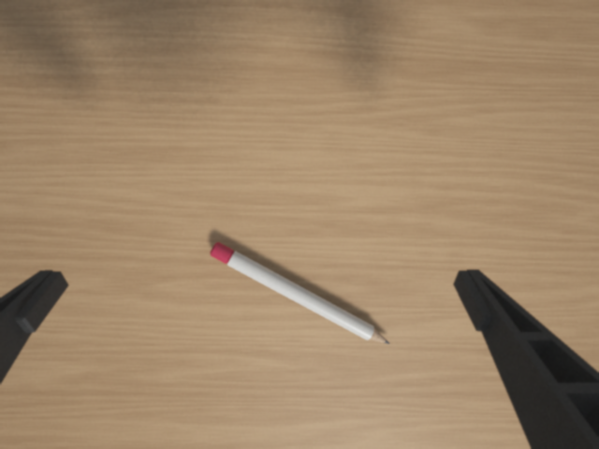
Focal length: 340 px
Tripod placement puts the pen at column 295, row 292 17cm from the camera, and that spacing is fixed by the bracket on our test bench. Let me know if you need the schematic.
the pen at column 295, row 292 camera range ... 17cm.
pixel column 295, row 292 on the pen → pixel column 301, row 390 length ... 6cm.
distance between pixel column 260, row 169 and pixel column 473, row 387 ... 16.8cm.
